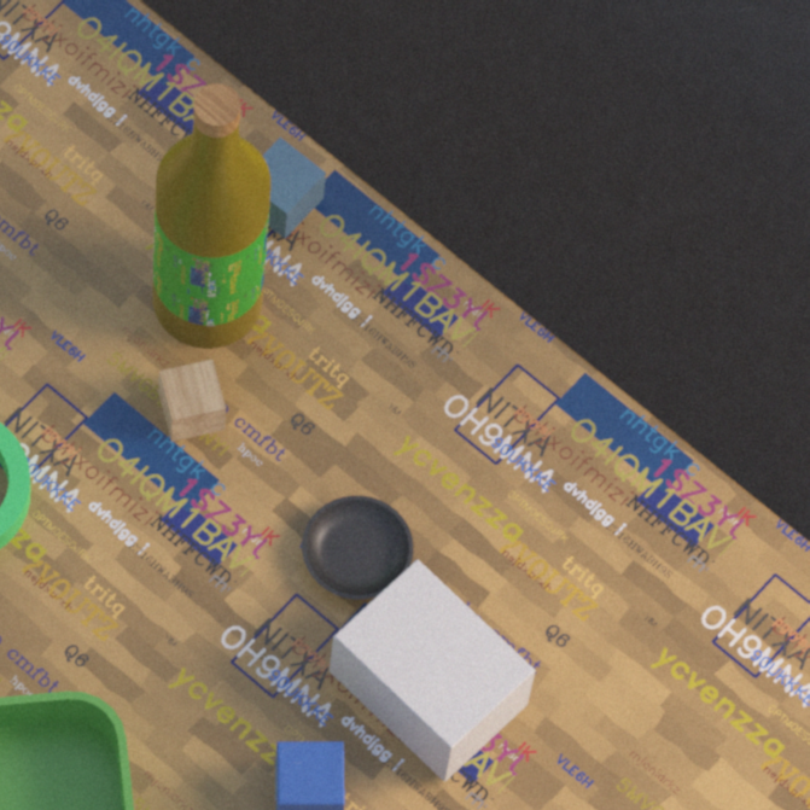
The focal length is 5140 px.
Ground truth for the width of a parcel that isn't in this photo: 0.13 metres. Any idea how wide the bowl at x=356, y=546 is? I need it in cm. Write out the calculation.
Depth ≈ 347.0 cm
Opposite edges: (318, 583), (392, 508)
Apparent span = √((392 - 318)² + (583 - 508)²) = 105 px
Real span = depth · apparent span / focal length = 347.0 · 105 / 5140 = 7.1 cm
